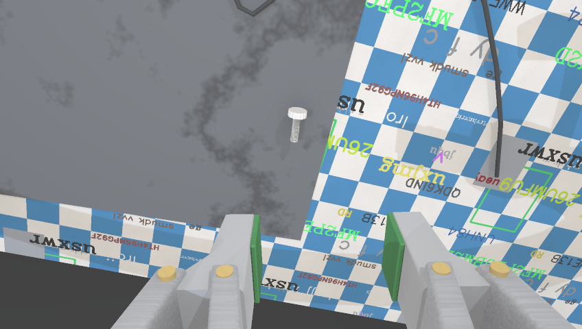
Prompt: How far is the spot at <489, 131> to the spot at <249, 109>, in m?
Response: Around 0.195 m, point to point.

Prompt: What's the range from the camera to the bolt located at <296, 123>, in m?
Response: The depth is 0.302 m.

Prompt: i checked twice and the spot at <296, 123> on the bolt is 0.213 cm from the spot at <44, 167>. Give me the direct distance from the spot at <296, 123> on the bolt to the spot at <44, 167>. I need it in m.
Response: Roughly 0.213 m. The 0.213 cm figure must have the wrong number or unit.

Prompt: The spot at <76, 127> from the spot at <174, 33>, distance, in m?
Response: Somewhere around 0.112 m.

